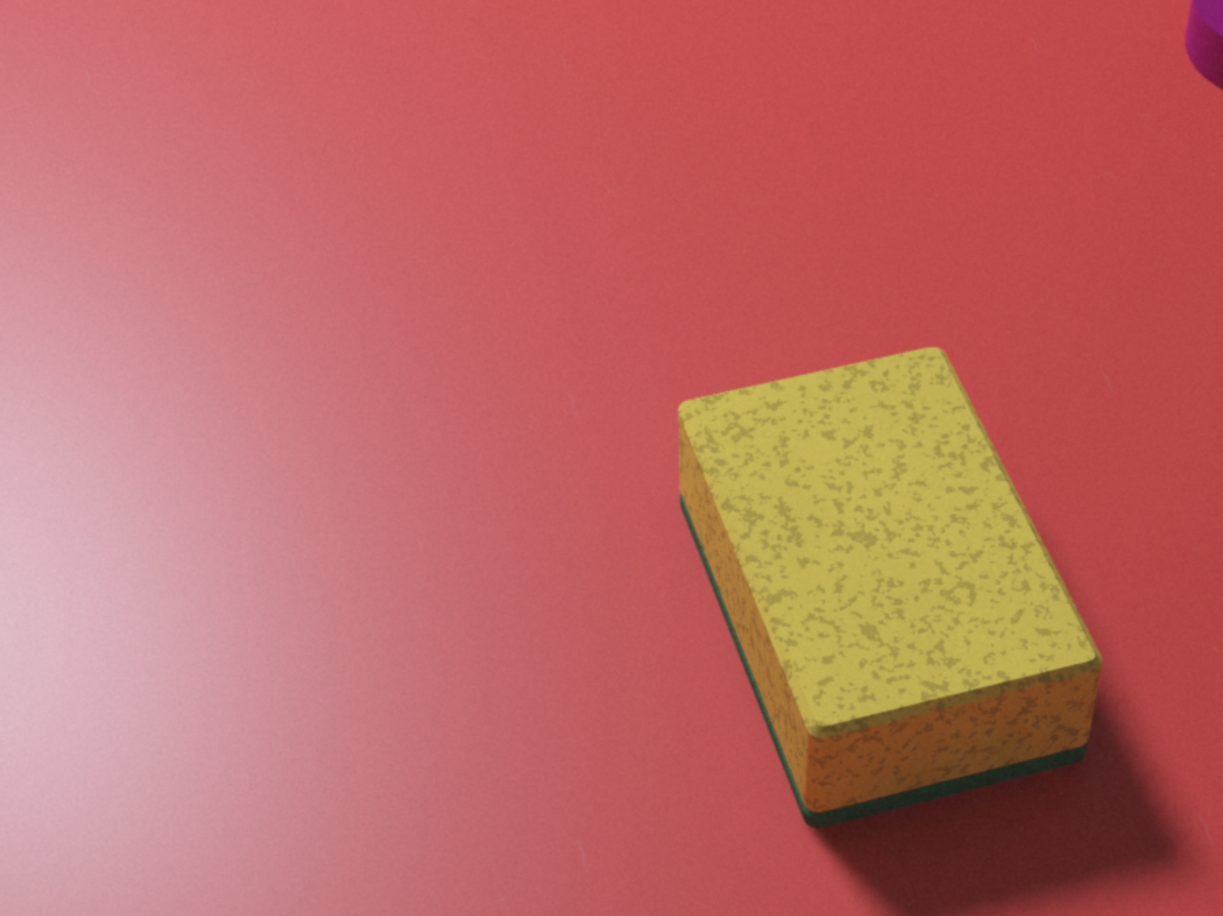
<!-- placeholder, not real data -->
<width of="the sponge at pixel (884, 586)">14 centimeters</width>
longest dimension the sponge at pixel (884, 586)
11.8 centimeters.
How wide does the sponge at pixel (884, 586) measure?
8 centimeters.
